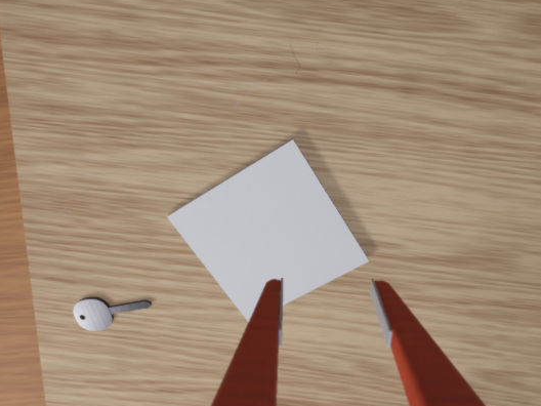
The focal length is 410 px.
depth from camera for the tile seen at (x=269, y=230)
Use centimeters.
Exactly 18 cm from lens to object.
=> 18 cm
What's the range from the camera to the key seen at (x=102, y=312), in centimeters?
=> 20 cm
